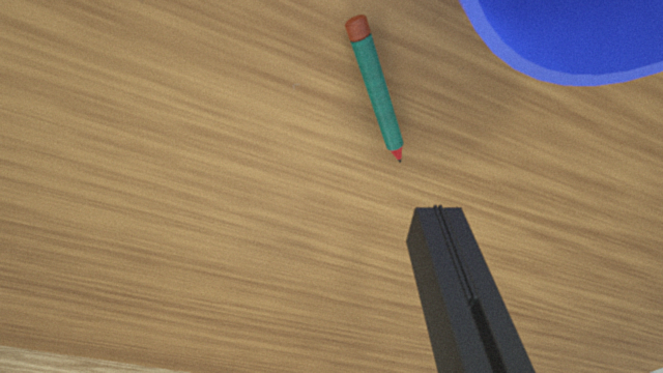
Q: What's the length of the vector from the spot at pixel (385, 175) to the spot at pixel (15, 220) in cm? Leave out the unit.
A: 28.6
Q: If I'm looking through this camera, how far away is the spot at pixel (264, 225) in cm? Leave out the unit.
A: 25.9
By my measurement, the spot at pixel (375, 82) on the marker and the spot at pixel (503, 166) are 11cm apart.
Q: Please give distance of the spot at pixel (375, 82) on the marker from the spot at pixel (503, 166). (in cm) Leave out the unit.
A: 11
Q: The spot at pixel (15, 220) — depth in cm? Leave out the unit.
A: 24.5
